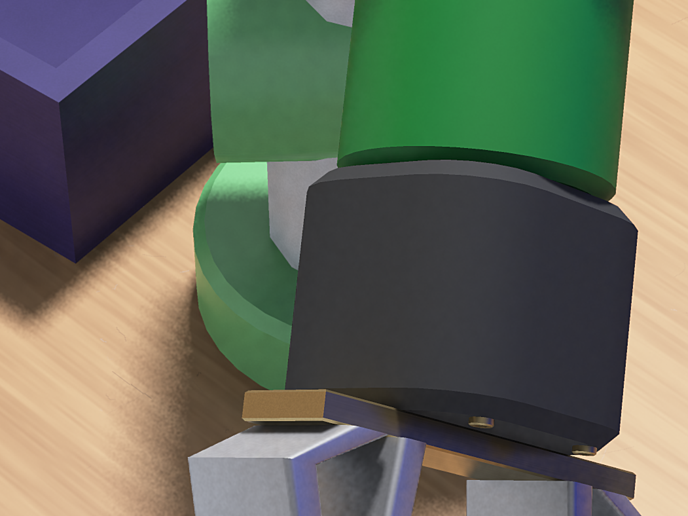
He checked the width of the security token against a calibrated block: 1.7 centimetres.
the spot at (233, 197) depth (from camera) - 105.1 centimetres
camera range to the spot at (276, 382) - 102.7 centimetres
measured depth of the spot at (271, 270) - 102.7 centimetres
